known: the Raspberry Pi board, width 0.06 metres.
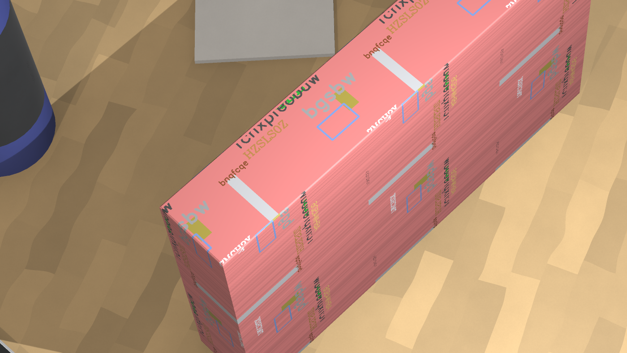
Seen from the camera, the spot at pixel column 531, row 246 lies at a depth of 1.202 metres.
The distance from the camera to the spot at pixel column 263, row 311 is 1.082 metres.
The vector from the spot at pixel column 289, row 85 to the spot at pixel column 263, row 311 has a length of 0.24 metres.
